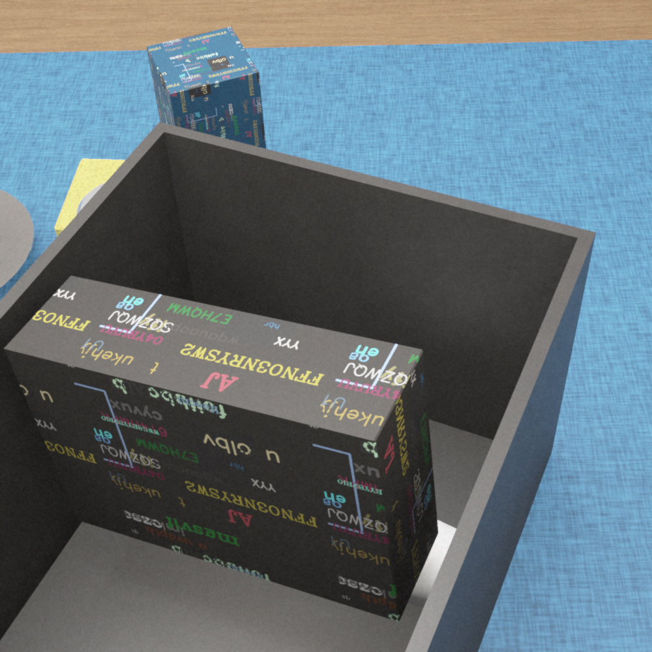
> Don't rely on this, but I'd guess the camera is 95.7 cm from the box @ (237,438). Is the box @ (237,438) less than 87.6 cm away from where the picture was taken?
yes
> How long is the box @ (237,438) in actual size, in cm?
about 25.3 cm
